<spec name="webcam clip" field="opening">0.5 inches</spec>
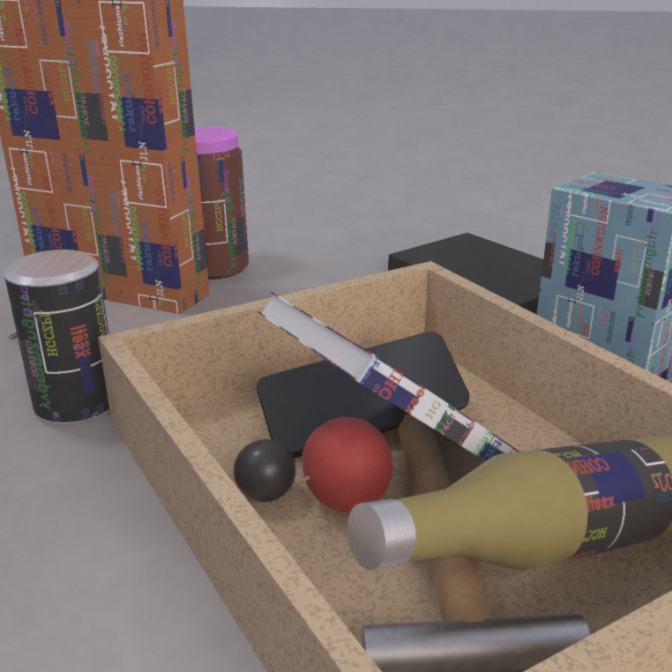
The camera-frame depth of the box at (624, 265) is 22.8 inches.
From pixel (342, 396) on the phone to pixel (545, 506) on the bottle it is 8.9 inches.
